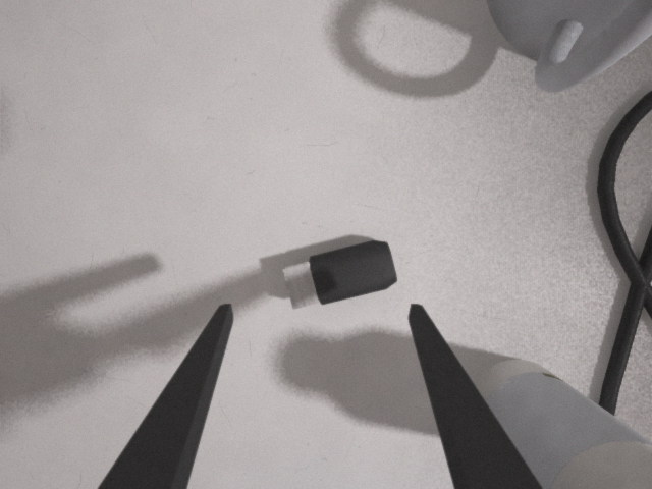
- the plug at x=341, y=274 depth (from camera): 0.158 m
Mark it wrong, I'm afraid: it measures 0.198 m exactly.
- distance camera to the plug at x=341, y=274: 0.198 m
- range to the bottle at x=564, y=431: 0.148 m
